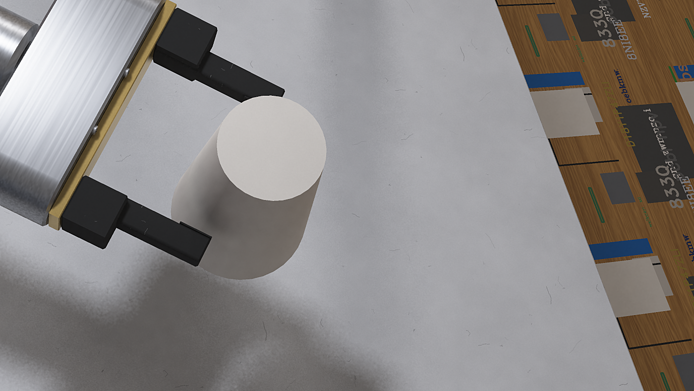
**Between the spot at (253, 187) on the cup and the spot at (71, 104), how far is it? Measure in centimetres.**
10.4

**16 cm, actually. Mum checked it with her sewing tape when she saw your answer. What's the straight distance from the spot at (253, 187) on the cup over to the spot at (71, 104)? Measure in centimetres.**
16

